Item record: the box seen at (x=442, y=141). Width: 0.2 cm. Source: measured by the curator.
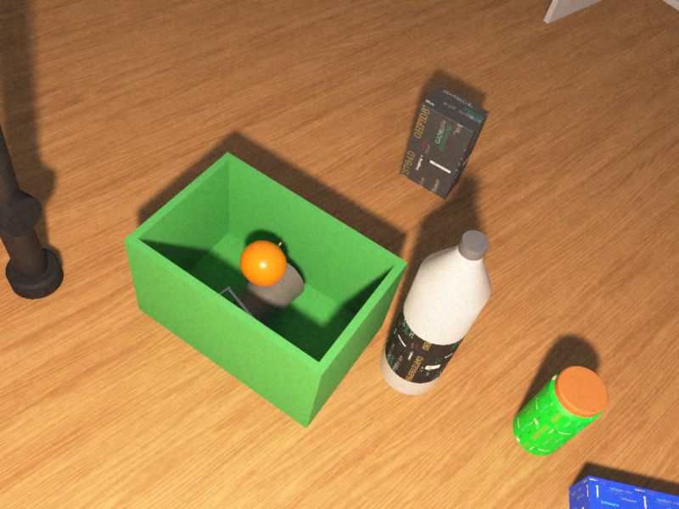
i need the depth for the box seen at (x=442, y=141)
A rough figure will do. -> 106 cm
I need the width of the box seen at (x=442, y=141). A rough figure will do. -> Roughly 11 cm. The 0.2 cm figure must have the wrong number or unit.
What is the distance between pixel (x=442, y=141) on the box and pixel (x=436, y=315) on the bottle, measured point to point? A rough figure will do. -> 41 cm
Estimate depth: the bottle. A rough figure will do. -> 74 cm
